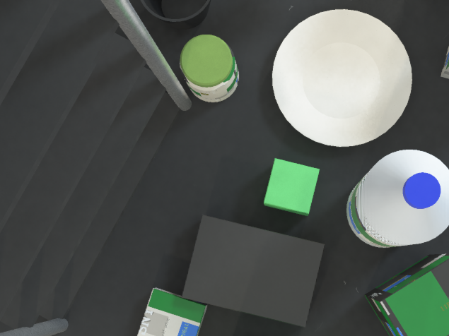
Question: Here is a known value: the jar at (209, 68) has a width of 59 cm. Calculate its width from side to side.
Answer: 59 cm can't be right. It looks like about 59 mm.

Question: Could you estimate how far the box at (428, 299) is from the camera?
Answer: 870 mm

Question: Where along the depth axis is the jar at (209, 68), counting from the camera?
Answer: 971 mm

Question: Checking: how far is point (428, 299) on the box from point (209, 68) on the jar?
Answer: 342 mm

